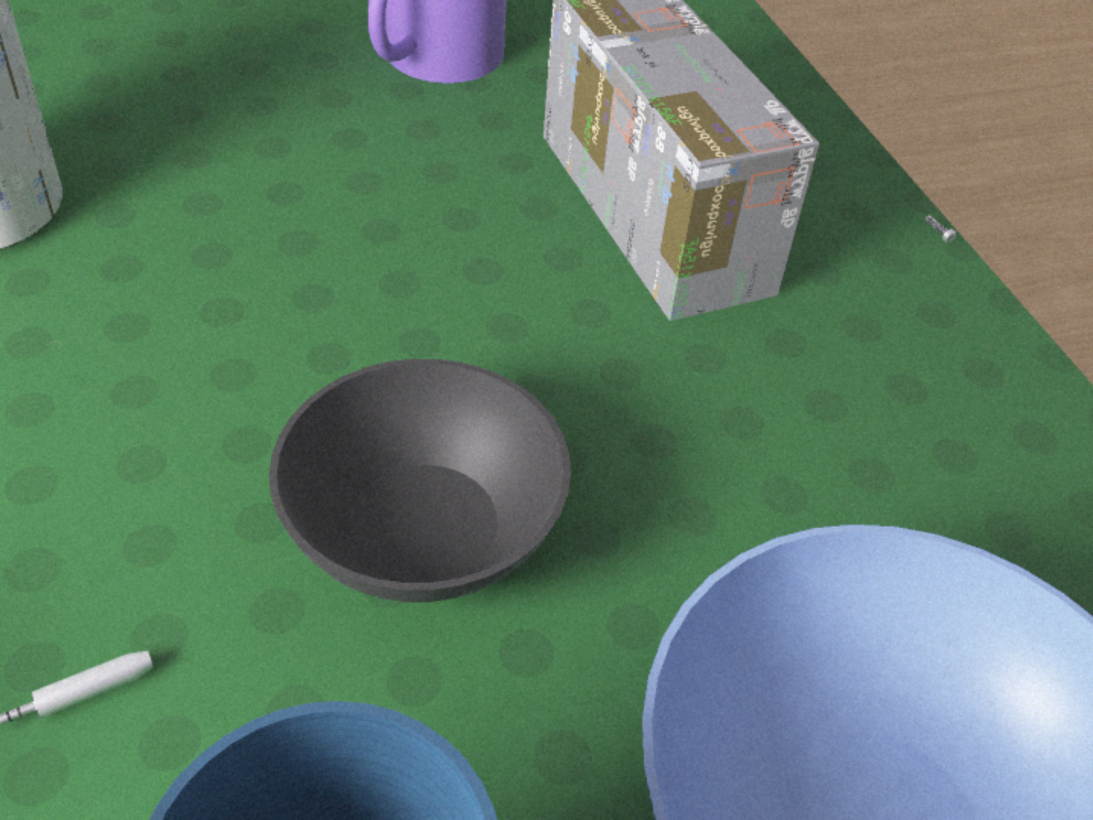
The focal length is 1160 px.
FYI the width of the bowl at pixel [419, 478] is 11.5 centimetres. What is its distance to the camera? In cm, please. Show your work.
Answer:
Real span = 11.5 cm (as stated)
Endpoints: (270, 480), (568, 480)
Apparent span = 568 - 270 = 298 px
Depth = focal length * real span / apparent span = 1160 * 11.5 / 298 = 44.8 cm
